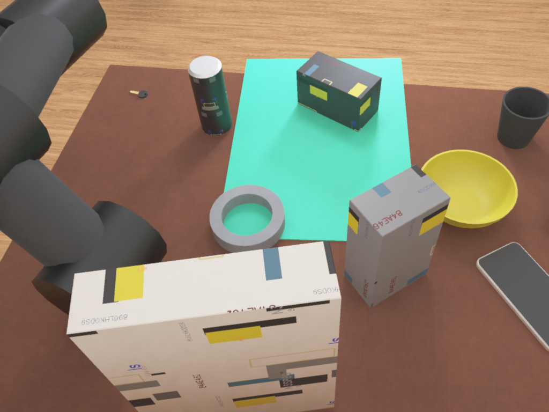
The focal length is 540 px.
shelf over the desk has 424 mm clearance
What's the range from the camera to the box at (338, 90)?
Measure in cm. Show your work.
Physical span ≈ 9.4 cm
Edge pixels: (325, 116), (349, 64)
Span in pixels = √((349 − 325)² + (116 − 64)²) = 57 px
Distance = focal length × physical span ÷ span in pixels = 540 × 9.4 ÷ 57 = 89.1 cm
